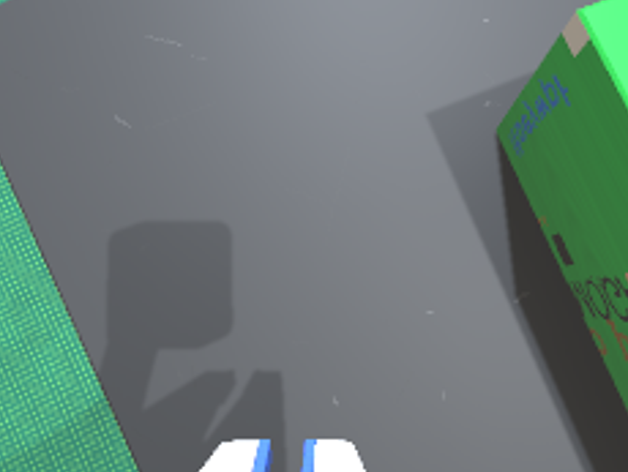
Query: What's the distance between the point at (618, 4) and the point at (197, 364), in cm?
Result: They're about 15.5 cm apart.
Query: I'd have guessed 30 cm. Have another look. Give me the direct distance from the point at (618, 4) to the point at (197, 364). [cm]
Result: About 15.5 cm.
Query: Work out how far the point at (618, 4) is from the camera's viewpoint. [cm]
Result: That's 9.4 cm.
